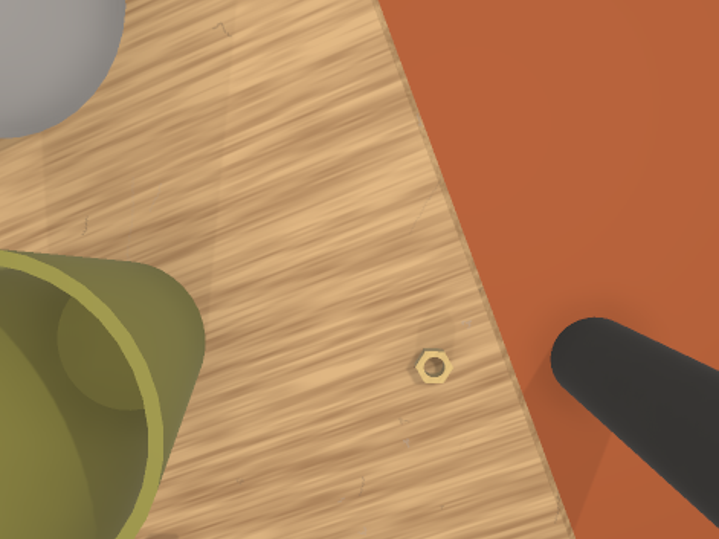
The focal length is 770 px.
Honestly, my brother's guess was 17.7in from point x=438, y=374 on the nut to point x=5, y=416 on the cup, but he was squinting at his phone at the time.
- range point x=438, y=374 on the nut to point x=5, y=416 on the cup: 5in
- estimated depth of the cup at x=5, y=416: 7.8in
